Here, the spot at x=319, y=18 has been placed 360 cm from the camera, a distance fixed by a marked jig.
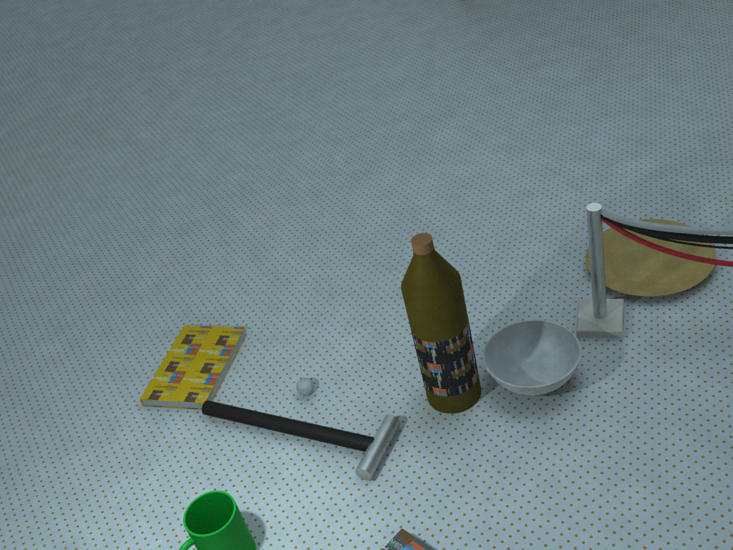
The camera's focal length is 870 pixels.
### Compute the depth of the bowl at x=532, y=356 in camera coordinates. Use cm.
182 cm

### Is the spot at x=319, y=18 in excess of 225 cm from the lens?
Yes

